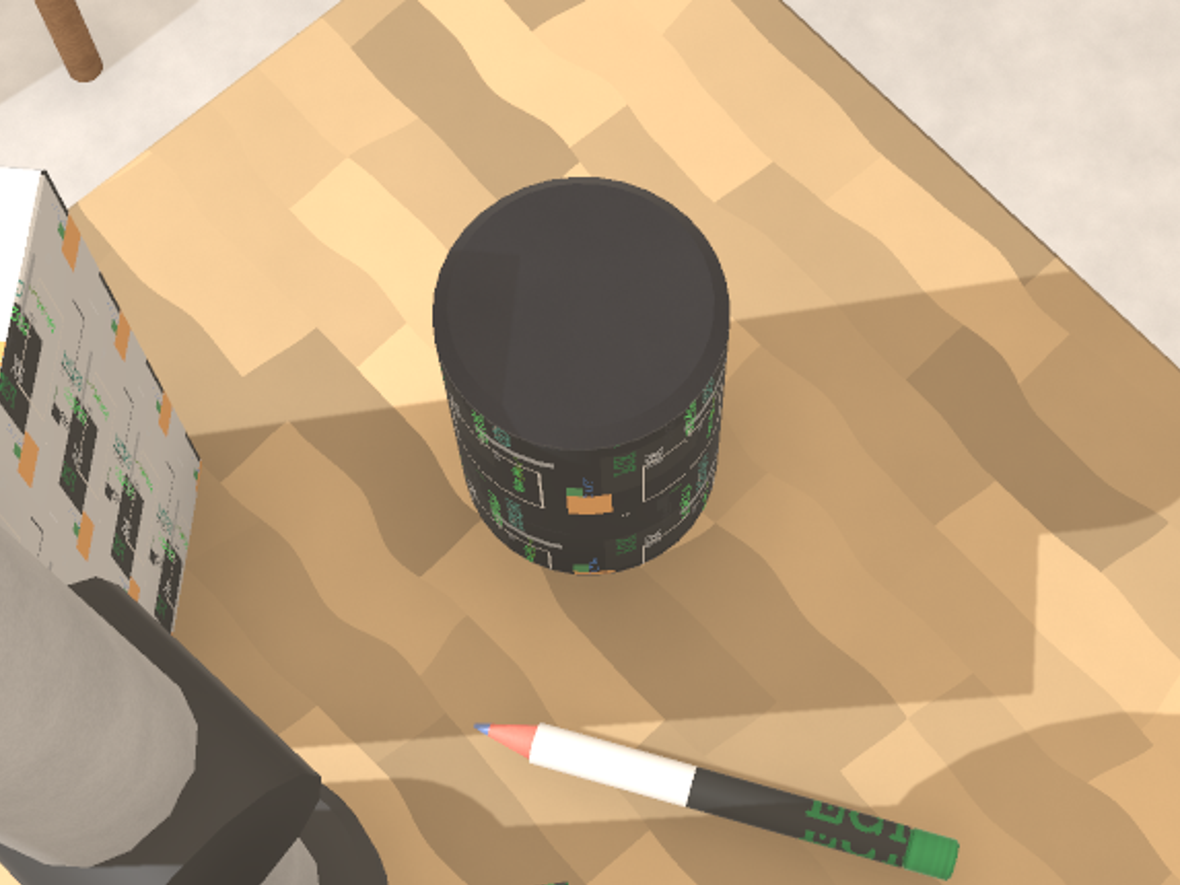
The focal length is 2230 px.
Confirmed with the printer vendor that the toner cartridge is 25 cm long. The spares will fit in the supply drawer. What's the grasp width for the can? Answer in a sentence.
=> The physical width of the can comes out to 7 cm.
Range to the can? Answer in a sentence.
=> The range from the camera to the can is 54.3 cm.
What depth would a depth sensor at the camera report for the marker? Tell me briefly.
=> The marker sits 60.7 cm from the camera.
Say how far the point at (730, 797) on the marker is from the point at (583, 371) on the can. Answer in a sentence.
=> A string stretched from the point at (730, 797) on the marker to the point at (583, 371) on the can would measure 13.5 cm.
